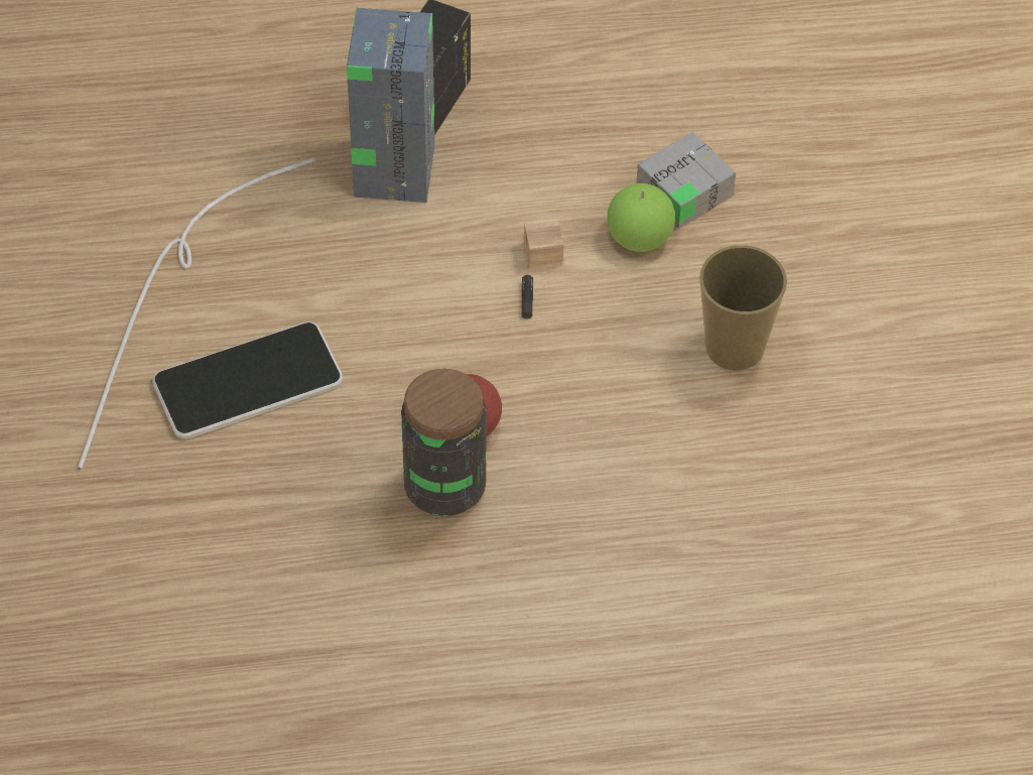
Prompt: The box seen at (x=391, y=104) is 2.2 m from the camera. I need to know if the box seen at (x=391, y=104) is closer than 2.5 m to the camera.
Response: Yes

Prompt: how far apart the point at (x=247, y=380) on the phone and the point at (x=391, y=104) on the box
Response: I get 0.24 m.

